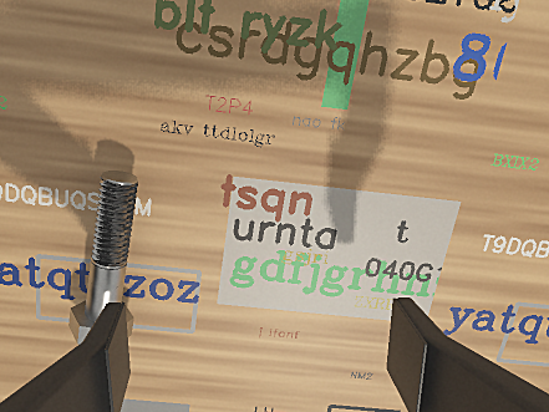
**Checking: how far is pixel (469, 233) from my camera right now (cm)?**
18.5cm

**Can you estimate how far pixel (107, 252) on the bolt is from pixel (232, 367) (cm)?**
7cm

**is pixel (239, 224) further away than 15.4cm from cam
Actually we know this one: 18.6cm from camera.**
yes

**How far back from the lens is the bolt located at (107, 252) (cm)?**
16.7cm

